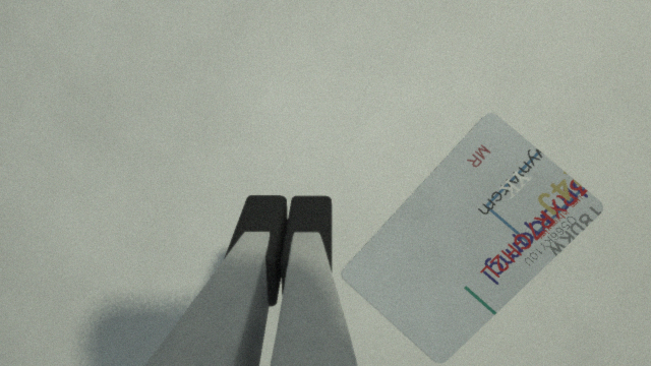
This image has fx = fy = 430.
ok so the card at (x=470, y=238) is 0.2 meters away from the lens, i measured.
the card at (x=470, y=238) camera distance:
0.2 meters
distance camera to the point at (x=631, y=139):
0.185 meters
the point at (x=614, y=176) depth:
0.187 meters
